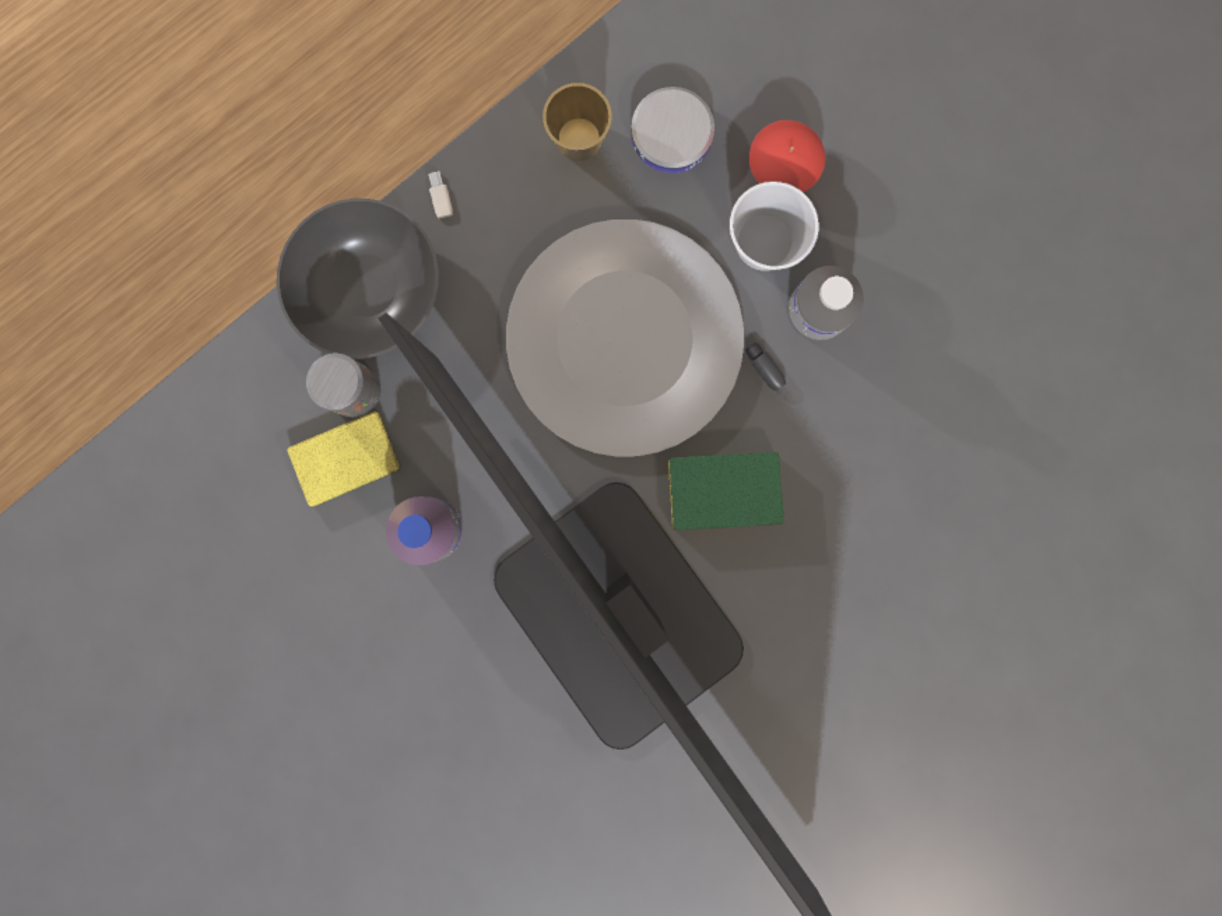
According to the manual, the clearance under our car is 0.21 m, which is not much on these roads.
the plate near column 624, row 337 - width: 0.24 m
